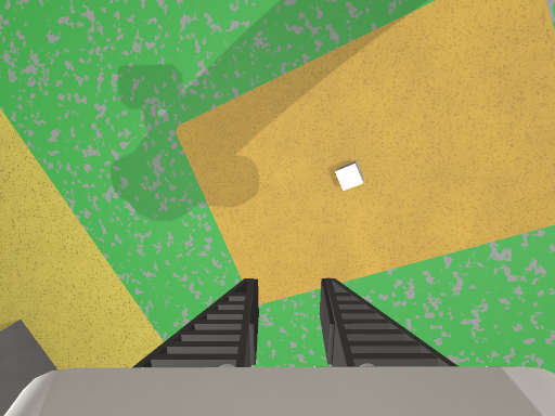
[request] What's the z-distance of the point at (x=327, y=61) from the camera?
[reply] 16 in
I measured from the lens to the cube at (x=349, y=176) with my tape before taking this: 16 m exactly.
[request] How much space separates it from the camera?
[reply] About 16 in, going by the photo. Is 16 m a typo?
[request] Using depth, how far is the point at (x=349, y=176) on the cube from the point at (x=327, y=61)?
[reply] 5 in
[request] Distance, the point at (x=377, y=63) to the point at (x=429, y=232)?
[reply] 8 in
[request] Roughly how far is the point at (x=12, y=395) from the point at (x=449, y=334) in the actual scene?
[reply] 70 in
